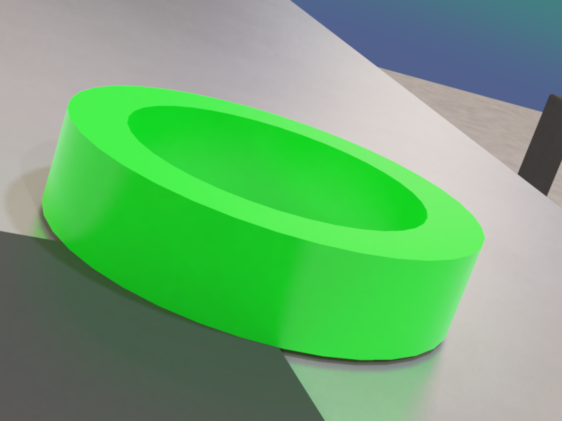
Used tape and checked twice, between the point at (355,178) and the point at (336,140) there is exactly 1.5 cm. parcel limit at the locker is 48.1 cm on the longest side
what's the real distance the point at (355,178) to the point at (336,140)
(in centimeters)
1.5 cm
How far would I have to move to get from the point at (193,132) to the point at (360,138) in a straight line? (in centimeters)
14.8 cm
